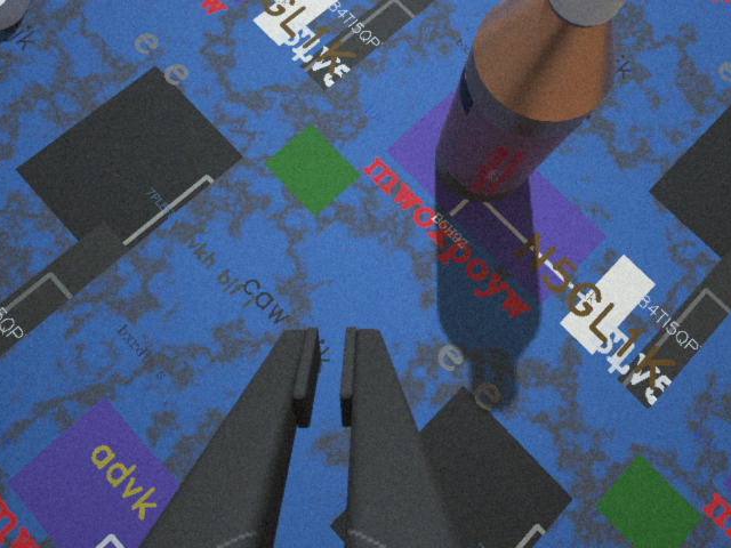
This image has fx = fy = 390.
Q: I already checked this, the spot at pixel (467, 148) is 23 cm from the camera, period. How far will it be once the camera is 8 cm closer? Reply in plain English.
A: Going by the figure you gave, it's 15 cm.
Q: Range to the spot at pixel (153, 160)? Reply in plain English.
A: Depth: 29.2 cm.
